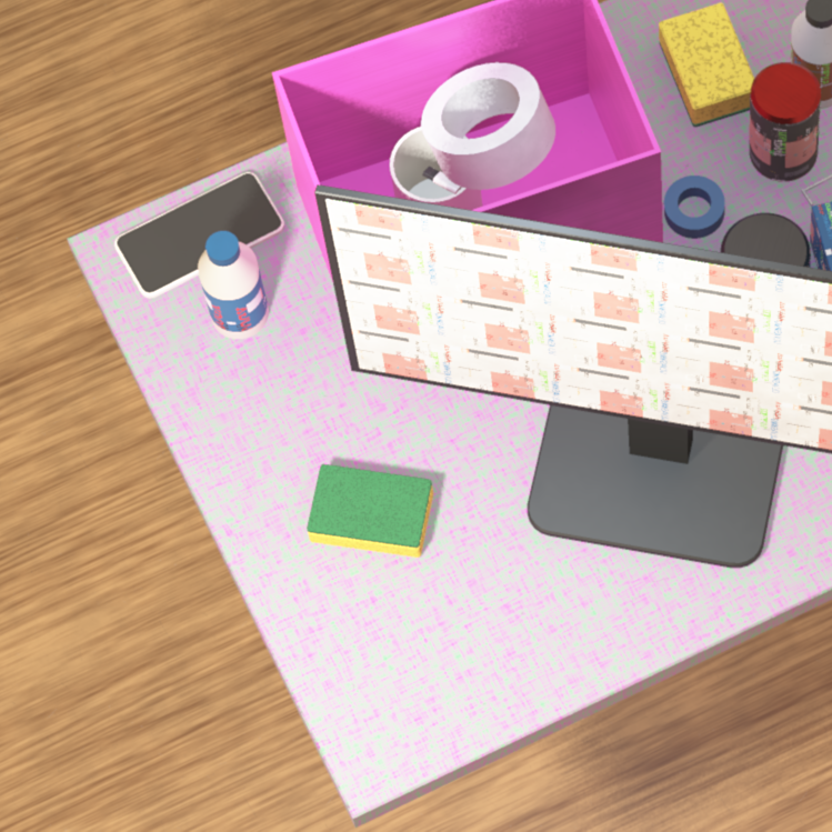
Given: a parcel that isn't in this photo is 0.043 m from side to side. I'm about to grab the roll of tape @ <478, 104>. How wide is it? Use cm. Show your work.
Depth ≈ 339.7 cm
Edge pixels: (433, 153), (544, 98)
Span in pixels = √((544 - 433)² + (153 - 98)²) = 124 px
Focal length ≈ 3740 px
Real span = depth · span in pixels / focal length = 339.7 · 124 / 3740 = 11.3 cm
